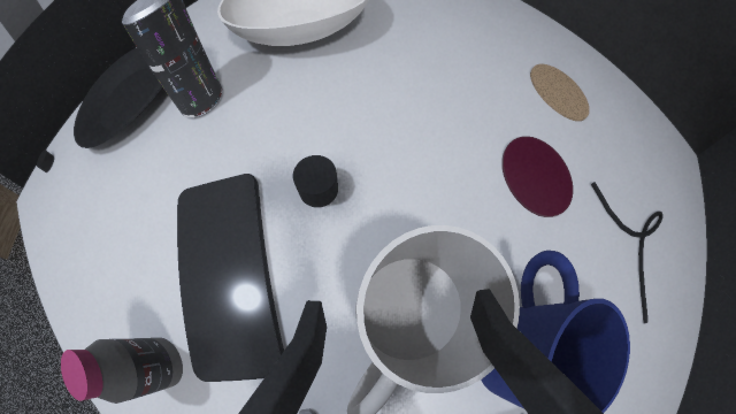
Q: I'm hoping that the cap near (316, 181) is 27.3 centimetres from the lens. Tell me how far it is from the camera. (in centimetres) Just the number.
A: 19.5
